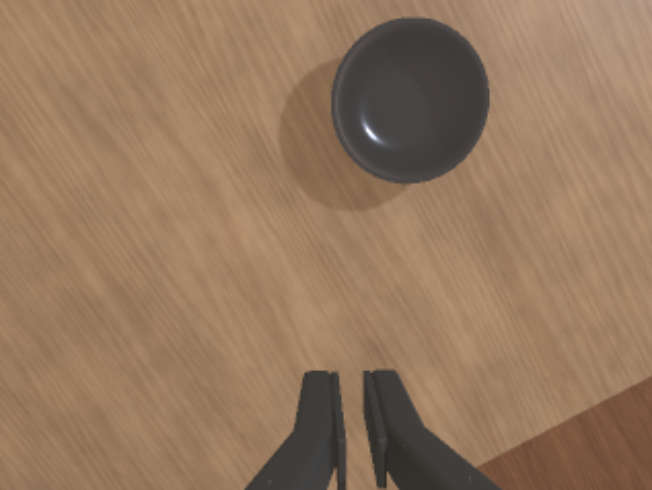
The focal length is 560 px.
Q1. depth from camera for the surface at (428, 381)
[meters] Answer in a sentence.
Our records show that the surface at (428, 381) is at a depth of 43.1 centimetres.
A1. You said it's 0.431 m.

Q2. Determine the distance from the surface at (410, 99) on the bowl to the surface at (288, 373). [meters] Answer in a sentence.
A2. I get 0.215 m.

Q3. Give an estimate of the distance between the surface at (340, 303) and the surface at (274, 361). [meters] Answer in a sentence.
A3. I get 0.066 m.

